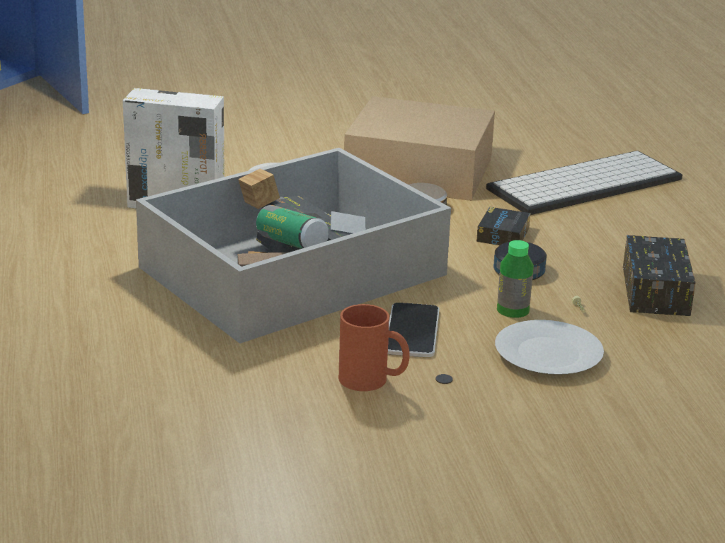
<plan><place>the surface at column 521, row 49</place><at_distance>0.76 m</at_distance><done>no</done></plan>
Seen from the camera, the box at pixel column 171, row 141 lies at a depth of 2.53 m.
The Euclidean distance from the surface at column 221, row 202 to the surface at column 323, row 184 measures 0.21 m.
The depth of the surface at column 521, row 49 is 3.45 m.
